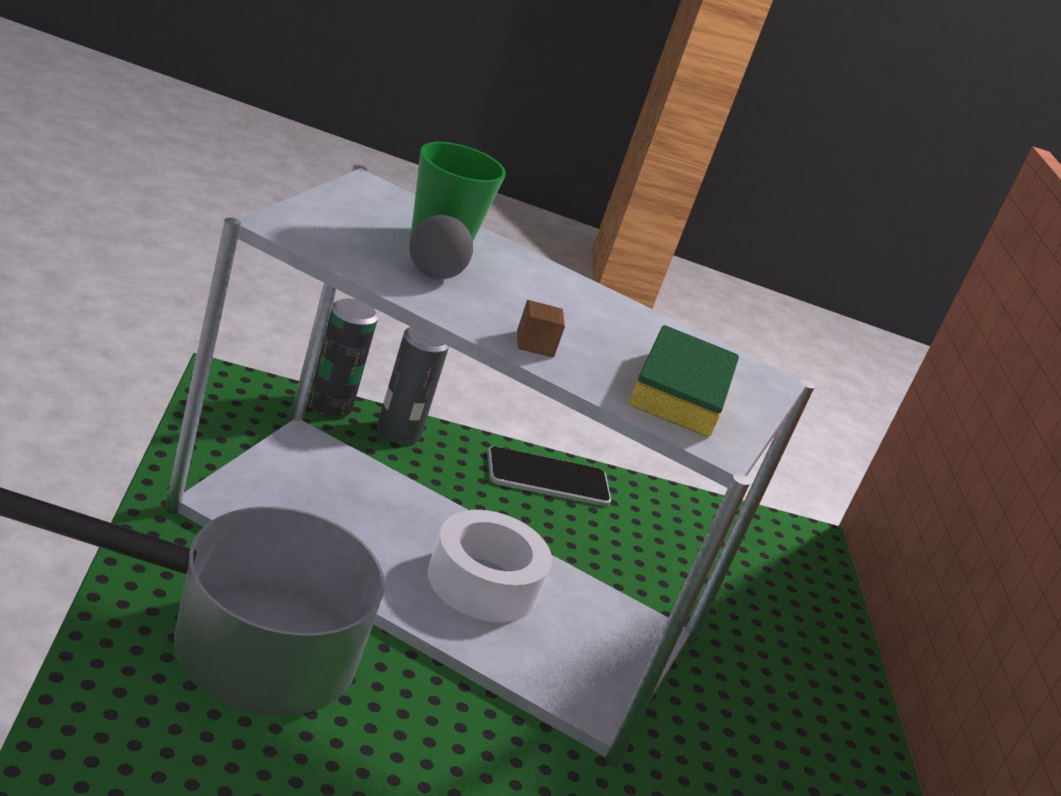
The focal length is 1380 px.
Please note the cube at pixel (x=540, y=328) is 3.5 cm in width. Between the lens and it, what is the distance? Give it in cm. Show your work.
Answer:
Actual size ~ 3.5 cm (from the question)
Edge pixels: (519, 323), (561, 334)
Apparent size = sqrt((561 - 519)**2 + (334 - 323)**2) = 43 px
Depth = focal length * actual size / apparent size = 1380 * 3.5 / 43 = 112.3 cm
